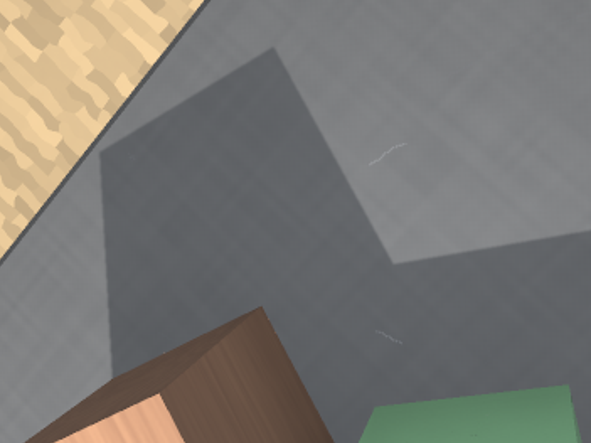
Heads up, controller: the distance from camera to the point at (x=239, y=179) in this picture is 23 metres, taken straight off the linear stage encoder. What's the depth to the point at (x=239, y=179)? It looks closer to 0.229 metres, so I'd double-check that 23 metres.
